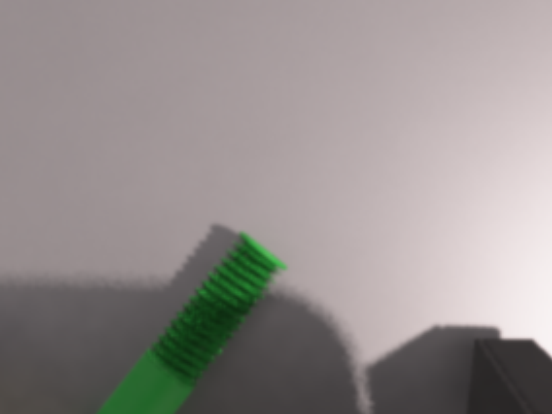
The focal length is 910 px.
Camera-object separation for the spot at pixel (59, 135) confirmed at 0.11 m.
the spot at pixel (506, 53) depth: 0.109 m.
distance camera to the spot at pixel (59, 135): 0.11 m.
